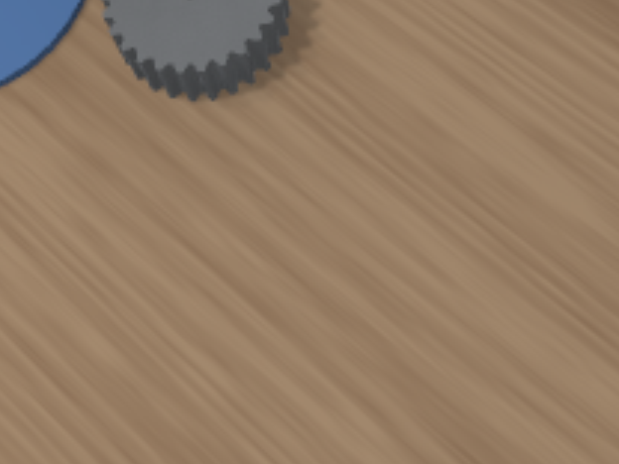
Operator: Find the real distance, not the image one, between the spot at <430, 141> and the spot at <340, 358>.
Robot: 6.5 centimeters.
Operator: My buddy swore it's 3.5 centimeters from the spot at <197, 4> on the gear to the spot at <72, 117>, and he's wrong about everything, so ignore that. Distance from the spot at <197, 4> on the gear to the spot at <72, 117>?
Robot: 5.1 centimeters.
